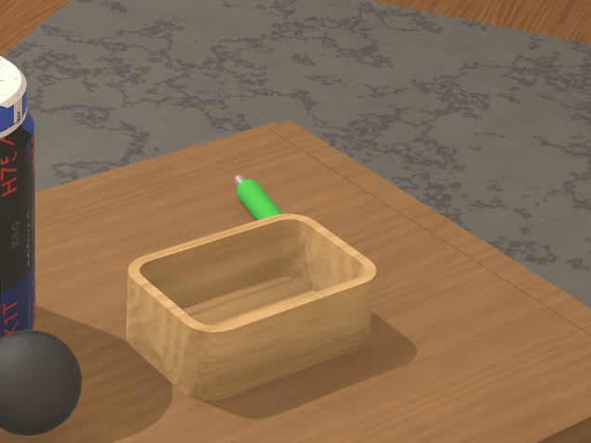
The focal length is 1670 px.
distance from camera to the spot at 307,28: 1728 mm
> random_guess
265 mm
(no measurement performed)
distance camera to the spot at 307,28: 1728 mm
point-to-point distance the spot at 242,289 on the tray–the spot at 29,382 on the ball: 143 mm
